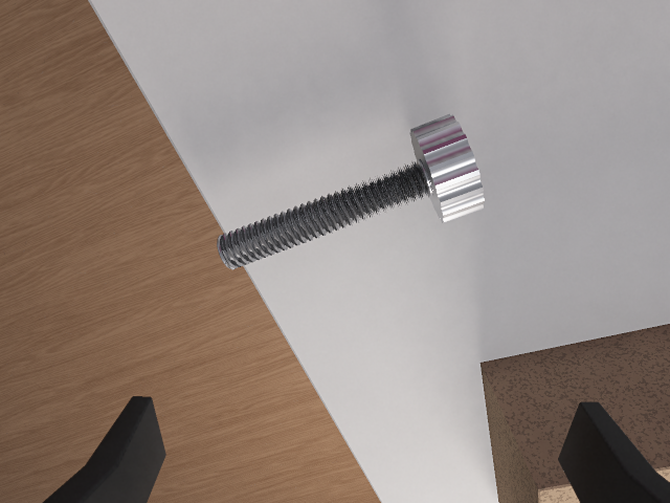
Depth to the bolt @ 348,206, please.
20.7 centimetres
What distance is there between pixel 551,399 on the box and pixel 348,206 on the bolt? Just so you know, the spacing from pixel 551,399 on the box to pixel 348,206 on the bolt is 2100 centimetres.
It looks closer to 17.2 centimetres, so I'd double-check that 2100 centimetres.
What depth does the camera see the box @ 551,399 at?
25.6 centimetres
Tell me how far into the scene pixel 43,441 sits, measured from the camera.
127.3 centimetres
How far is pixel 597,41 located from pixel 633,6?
1.9 centimetres
